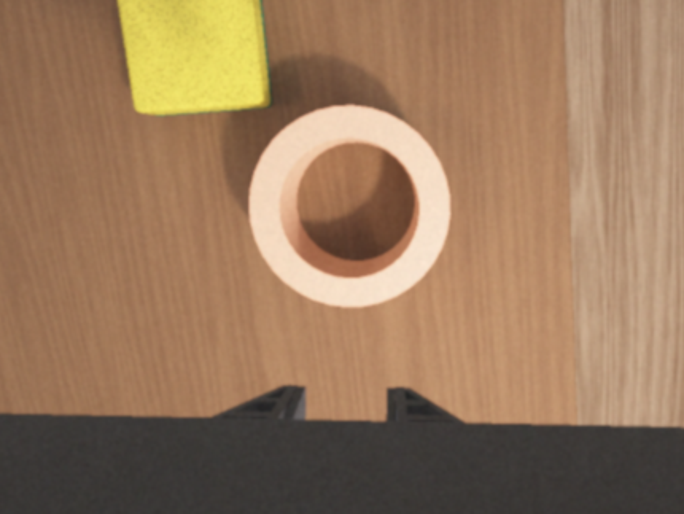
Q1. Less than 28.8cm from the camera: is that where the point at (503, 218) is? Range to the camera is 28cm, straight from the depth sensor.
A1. Yes

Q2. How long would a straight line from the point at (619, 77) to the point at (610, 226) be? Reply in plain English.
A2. 26.4cm

